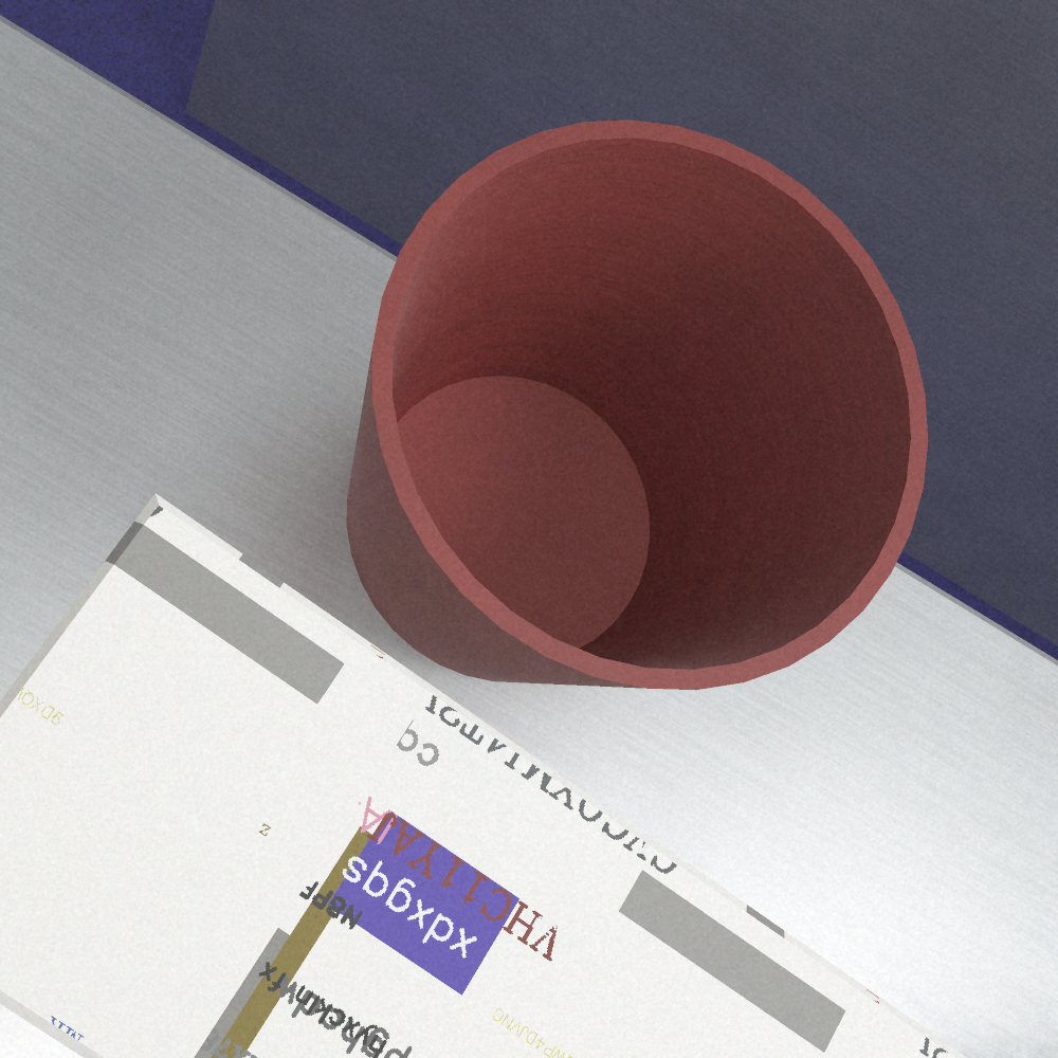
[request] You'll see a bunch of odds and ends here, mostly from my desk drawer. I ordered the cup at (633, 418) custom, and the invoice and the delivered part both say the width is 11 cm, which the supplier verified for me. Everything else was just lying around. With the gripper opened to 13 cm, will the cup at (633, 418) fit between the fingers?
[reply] yes
